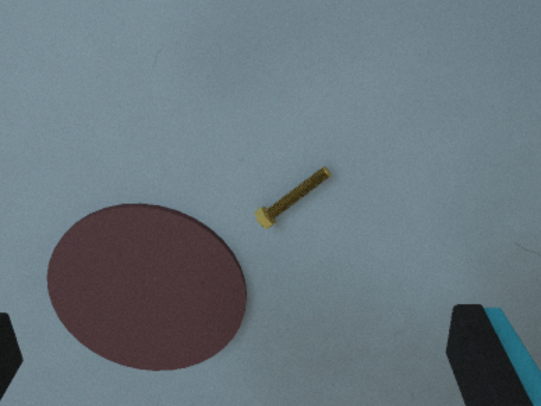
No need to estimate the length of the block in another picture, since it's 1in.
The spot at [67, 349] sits 12in from the camera.
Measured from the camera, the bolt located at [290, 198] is 10in away.
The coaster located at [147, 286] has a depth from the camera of 11in.
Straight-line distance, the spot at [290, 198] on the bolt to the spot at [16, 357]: 5in.
